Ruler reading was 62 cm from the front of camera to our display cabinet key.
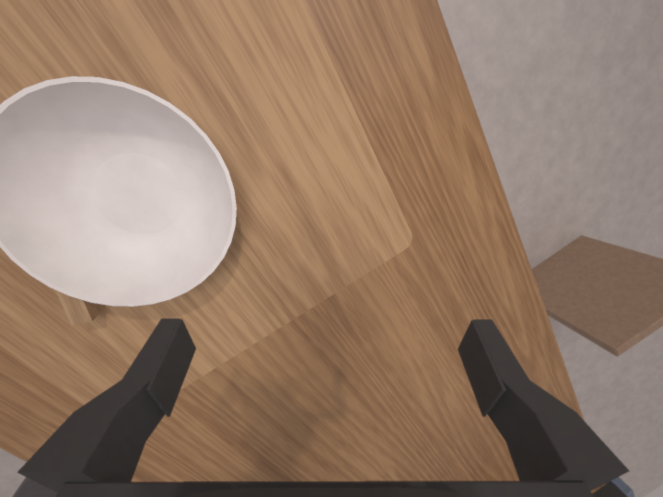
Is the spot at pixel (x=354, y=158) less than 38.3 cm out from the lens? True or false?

True

